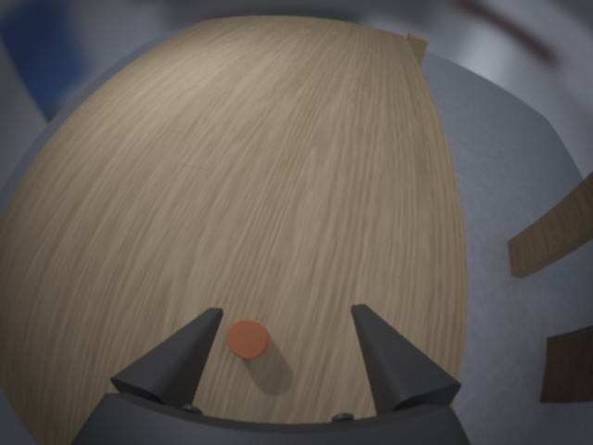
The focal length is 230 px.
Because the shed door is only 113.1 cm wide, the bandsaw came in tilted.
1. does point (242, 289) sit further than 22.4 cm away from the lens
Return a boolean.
False
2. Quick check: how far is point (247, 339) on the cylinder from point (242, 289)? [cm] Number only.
4.8
